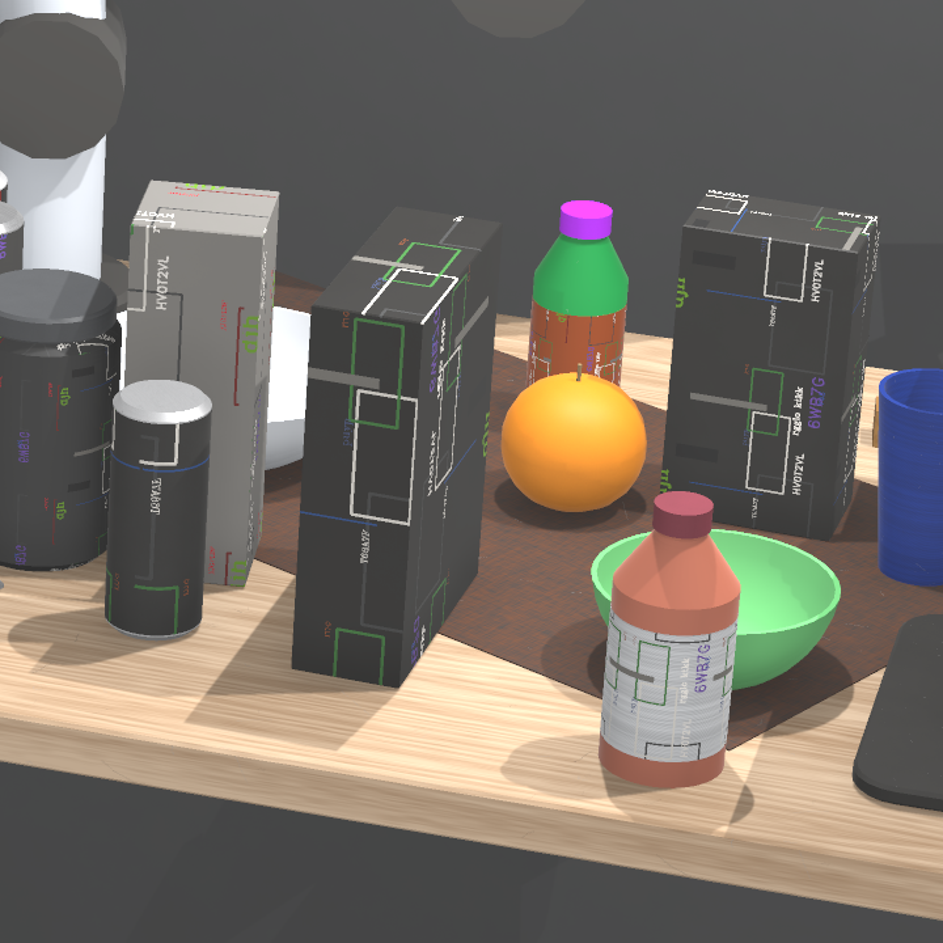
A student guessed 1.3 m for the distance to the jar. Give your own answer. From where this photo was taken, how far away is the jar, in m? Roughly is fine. 2.8 m
